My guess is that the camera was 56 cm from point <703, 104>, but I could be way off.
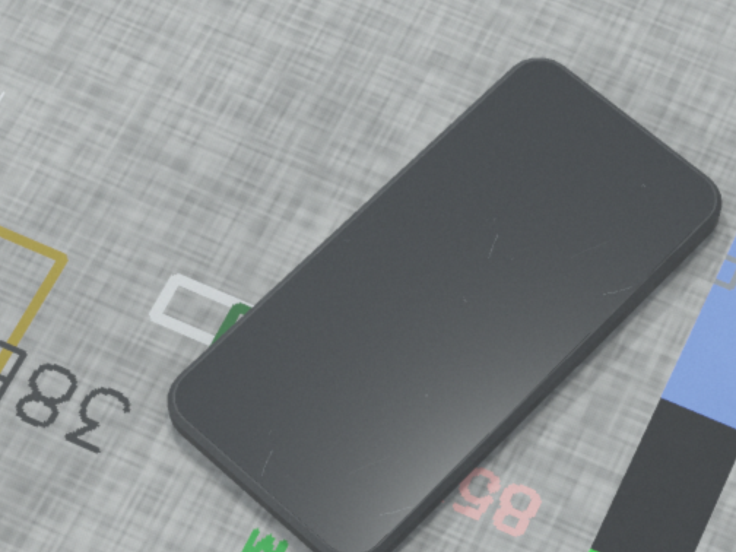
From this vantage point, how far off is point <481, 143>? 63.8 cm
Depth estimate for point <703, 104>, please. 65.3 cm
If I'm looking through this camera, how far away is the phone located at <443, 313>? 61.5 cm
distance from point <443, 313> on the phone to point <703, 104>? 9.5 cm
